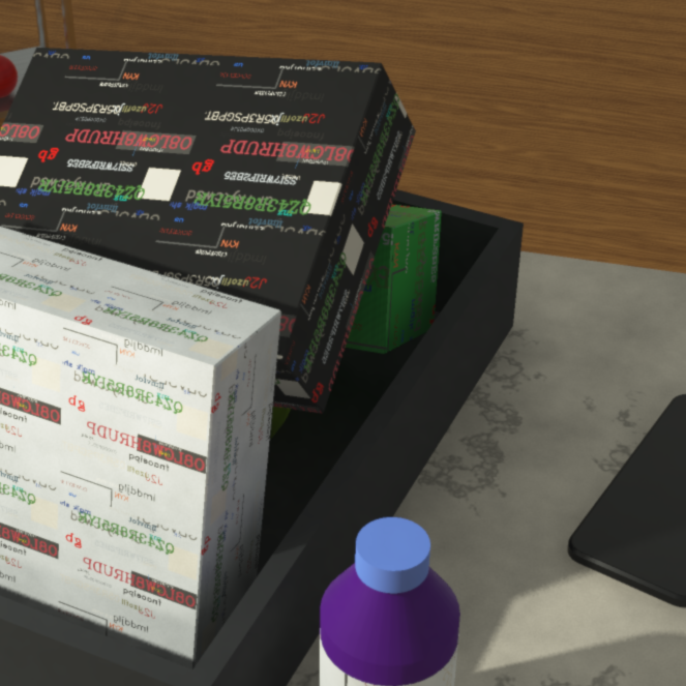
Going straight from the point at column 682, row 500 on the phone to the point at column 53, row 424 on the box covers 0.339 meters.
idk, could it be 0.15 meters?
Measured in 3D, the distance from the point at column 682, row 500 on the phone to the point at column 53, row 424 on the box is 0.339 meters.
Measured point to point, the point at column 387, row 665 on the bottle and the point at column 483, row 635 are 0.143 meters apart.
